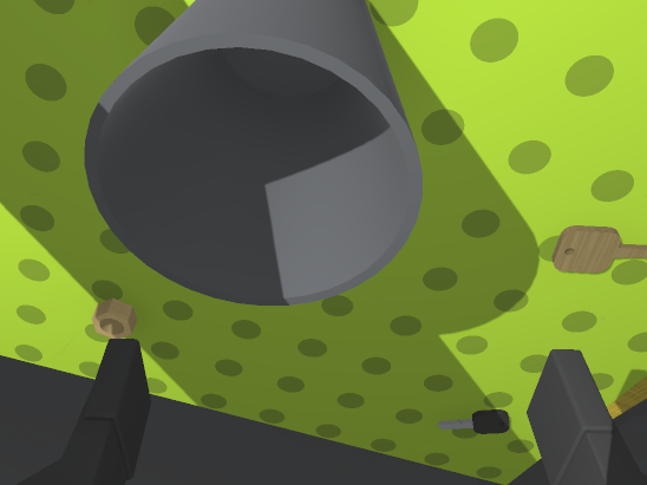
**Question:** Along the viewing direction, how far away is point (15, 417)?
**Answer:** ~72.3 inches

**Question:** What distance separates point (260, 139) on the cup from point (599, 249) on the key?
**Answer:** ~6.2 inches

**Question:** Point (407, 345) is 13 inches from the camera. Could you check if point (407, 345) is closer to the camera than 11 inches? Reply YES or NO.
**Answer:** NO

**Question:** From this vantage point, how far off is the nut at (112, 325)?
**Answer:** ~12.8 inches

